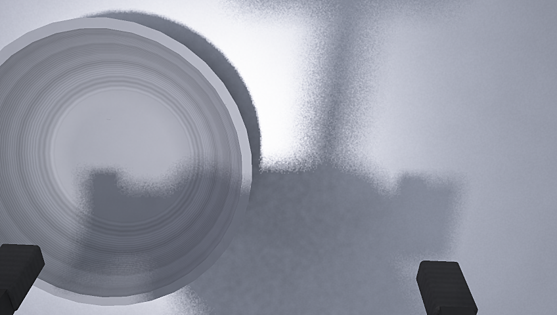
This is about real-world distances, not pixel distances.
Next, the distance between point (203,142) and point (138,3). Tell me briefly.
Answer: Looks like 5.1 centimeters.
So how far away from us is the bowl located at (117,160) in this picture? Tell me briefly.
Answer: Maybe 16.5 centimeters.
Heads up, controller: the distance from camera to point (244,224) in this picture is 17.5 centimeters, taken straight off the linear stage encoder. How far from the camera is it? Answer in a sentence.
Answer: It's 17.5 centimeters away.
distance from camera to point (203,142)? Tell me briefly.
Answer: Depth: 16.3 centimeters.
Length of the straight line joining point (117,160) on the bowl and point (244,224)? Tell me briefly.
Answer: 5 centimeters
